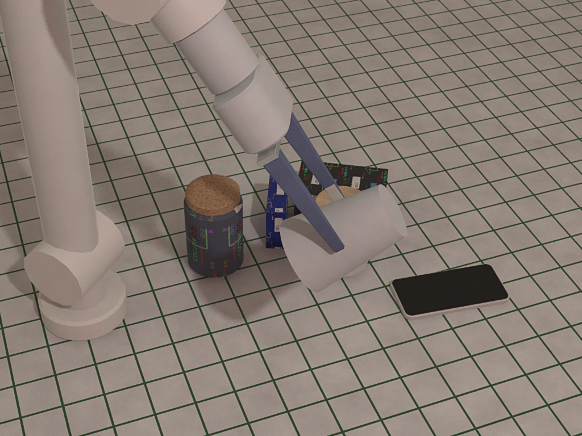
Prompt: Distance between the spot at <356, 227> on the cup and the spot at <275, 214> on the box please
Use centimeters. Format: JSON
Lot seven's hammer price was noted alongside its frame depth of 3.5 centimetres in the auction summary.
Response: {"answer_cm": 40.5}

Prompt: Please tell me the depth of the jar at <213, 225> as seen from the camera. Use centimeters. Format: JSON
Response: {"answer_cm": 122.5}

